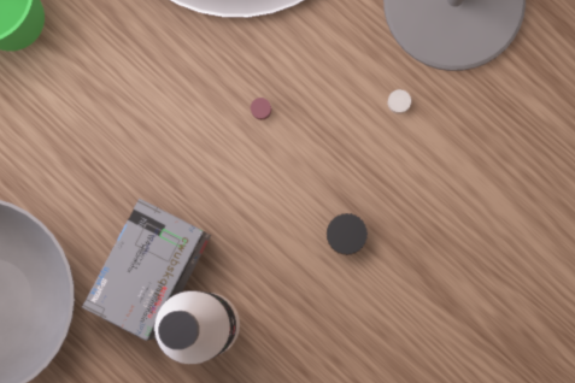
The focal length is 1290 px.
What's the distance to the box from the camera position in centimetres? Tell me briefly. Looks like 113.9 cm.
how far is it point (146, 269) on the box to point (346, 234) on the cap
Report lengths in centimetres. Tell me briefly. 18.5 cm
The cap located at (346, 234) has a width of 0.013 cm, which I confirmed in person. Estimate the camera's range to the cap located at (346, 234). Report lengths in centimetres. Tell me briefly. About 118.5 cm.
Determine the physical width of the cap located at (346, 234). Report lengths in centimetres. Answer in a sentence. Roughly 3.6 cm. The 0.013 cm figure must have the wrong number or unit.
